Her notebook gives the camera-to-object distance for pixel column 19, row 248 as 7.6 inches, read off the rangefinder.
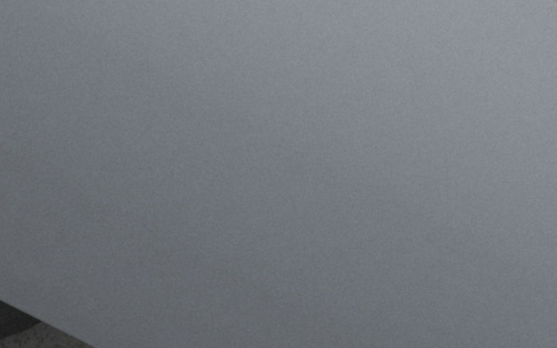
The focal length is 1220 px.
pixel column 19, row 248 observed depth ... 7.6 inches
